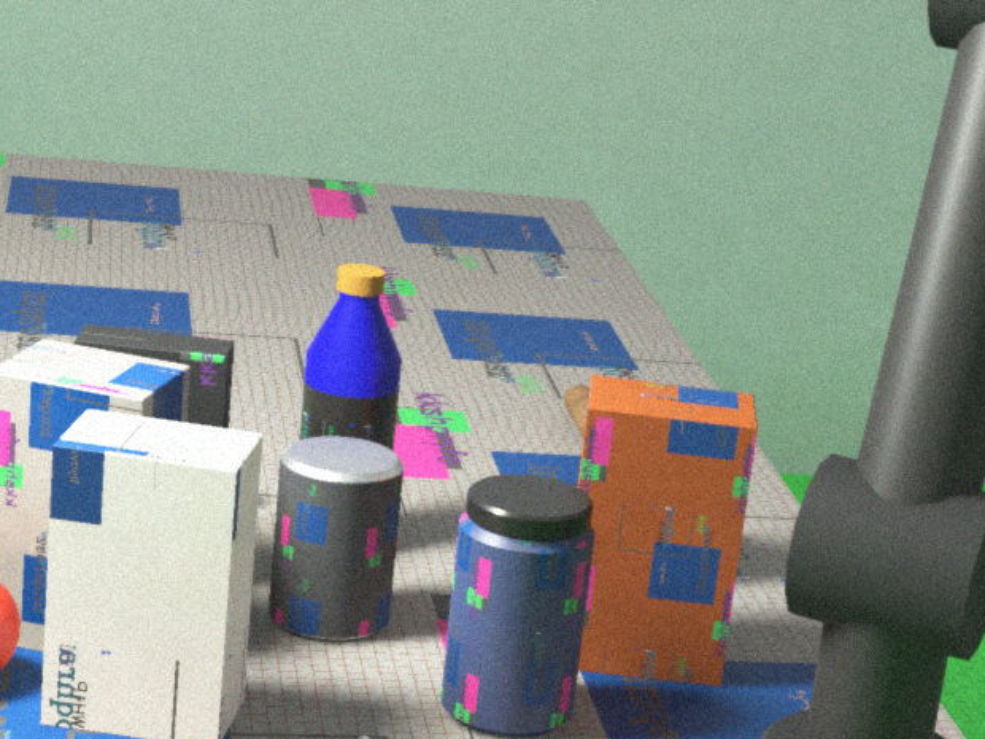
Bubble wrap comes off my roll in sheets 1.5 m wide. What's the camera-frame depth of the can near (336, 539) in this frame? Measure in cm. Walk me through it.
True span ≈ 7.2 cm
Edges: (275, 534), (395, 544)
Span in the image = √((395 - 275)² + (544 - 534)²) = 120 px
Focal length ≈ 2420 px
Distance = focal length × true span / span in the image = 2420 × 7.2 / 120 = 145.2 cm
